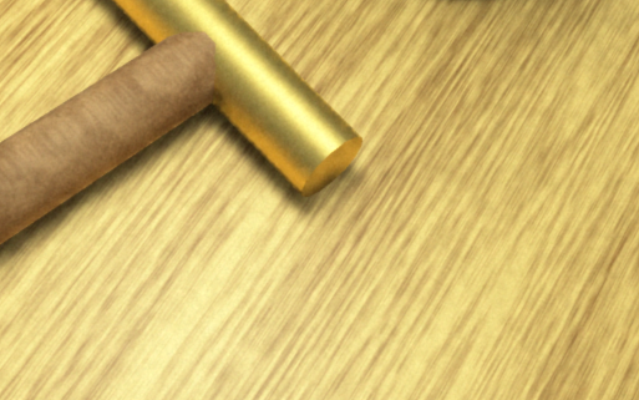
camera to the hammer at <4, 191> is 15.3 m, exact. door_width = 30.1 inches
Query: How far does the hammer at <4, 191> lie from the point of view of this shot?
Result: About 15.3 inches, going by the photo. Is 15.3 m a typo?
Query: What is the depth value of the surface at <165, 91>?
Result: roughly 16.3 inches
